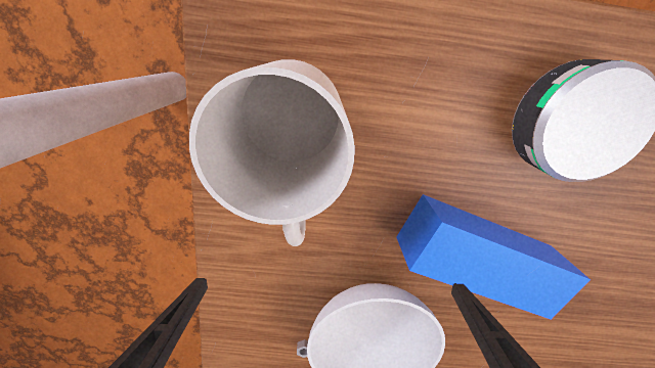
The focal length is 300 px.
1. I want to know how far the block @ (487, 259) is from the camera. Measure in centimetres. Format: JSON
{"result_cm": 23.6}
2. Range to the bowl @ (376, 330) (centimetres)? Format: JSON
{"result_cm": 32.6}
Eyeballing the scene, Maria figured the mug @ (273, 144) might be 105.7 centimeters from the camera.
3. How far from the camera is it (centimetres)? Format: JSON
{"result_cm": 23.9}
